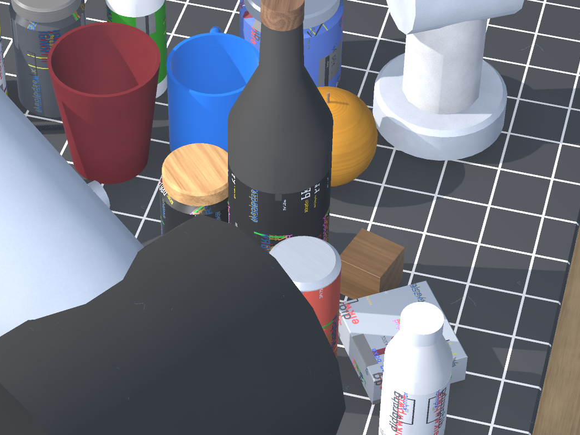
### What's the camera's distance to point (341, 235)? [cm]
163 cm, roughly.

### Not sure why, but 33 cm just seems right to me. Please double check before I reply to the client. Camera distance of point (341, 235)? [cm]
I'd say 163 cm.

